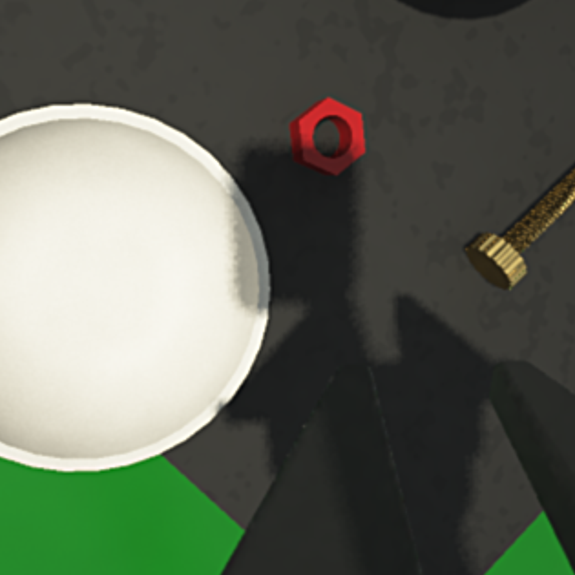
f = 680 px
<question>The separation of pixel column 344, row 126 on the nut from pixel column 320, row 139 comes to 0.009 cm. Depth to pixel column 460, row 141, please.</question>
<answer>0.223 metres.</answer>
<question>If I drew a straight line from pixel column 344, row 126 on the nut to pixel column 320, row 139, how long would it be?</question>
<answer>Roughly 0.009 metres. The 0.009 cm figure must have the wrong number or unit.</answer>
